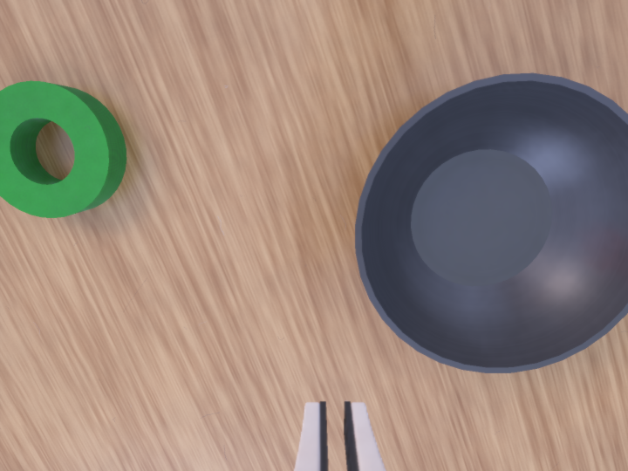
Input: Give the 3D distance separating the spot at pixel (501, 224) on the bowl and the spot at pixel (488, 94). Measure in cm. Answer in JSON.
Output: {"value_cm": 7.1}
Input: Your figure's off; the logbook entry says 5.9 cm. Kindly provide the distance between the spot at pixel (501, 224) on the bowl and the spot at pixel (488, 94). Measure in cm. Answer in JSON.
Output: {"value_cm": 5.9}
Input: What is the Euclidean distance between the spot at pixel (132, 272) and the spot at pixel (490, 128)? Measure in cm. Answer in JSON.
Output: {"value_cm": 16.8}
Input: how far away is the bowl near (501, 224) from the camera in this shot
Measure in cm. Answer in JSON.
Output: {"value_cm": 18.7}
